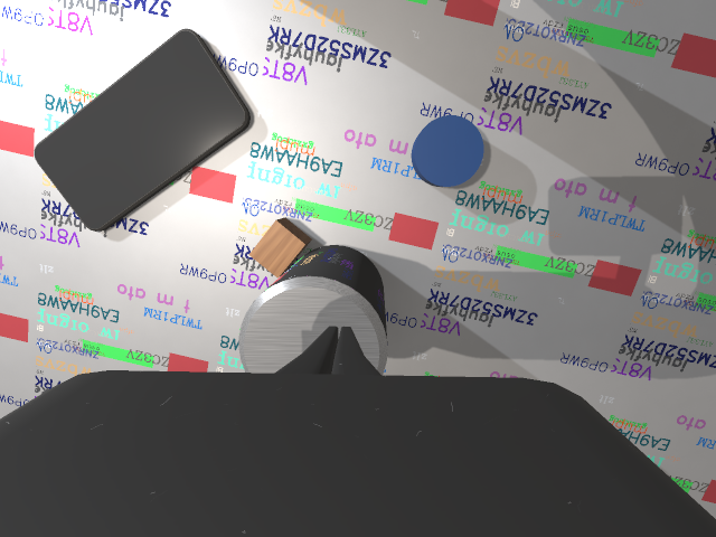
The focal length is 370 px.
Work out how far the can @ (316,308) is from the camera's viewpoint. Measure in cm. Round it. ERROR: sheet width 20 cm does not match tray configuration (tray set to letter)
17
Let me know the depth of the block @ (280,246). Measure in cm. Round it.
25
